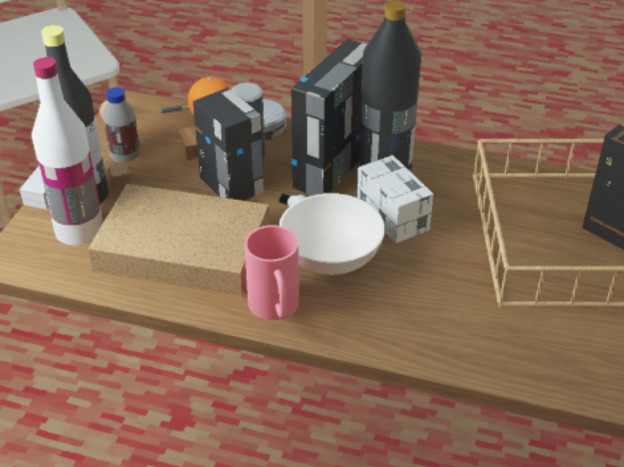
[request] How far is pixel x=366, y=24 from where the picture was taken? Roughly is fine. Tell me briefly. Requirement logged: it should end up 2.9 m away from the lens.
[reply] 3.8 m.
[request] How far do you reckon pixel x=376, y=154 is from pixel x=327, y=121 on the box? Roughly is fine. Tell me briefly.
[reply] Straight line: 0.1 m.
